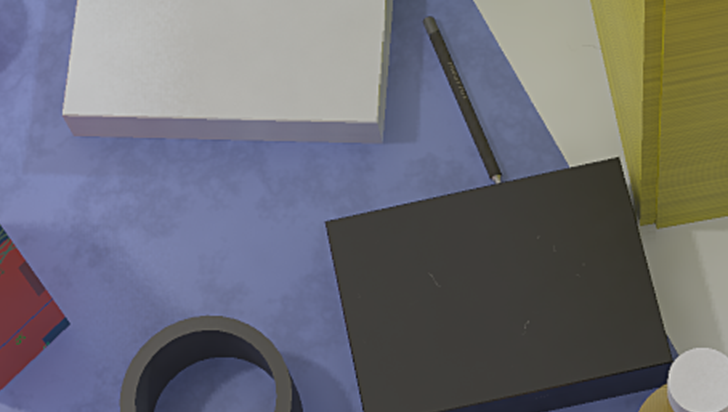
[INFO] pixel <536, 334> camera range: 119.3 cm
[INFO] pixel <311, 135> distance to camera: 128.4 cm
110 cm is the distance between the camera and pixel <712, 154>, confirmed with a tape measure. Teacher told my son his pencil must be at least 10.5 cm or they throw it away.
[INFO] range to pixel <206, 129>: 121.5 cm
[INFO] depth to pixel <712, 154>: 110 cm
